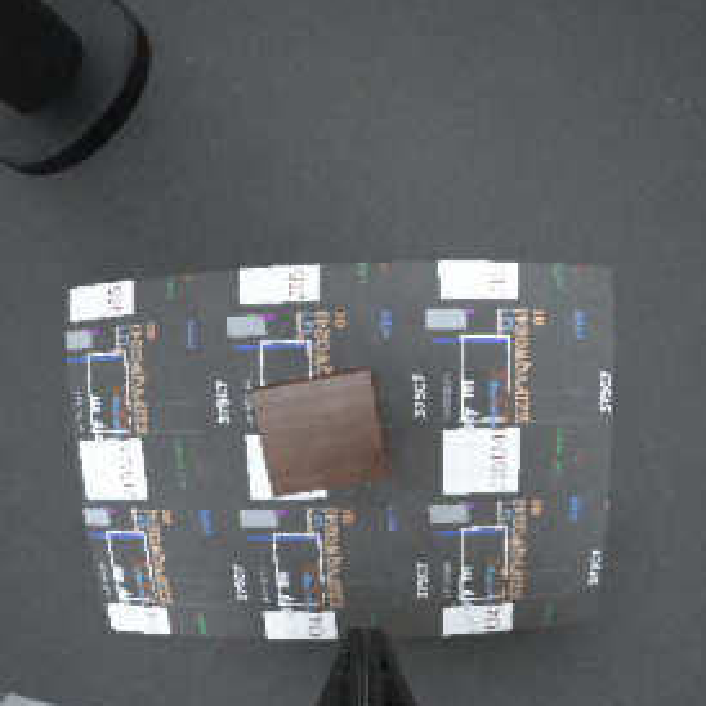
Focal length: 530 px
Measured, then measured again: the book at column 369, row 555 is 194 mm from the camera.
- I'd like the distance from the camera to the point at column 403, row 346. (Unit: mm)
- Depth: 192 mm.
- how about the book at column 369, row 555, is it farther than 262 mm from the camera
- Nope
